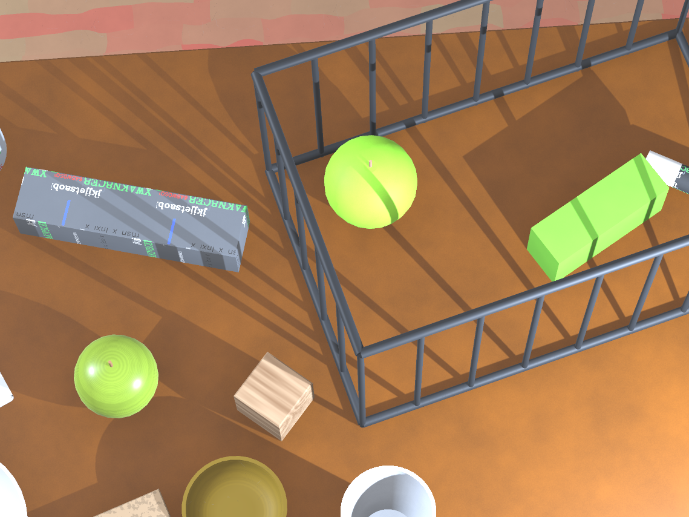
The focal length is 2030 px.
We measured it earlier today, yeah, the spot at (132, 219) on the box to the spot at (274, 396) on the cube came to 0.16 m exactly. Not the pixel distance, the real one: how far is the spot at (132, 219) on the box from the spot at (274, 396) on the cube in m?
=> Straight line: 0.16 m.
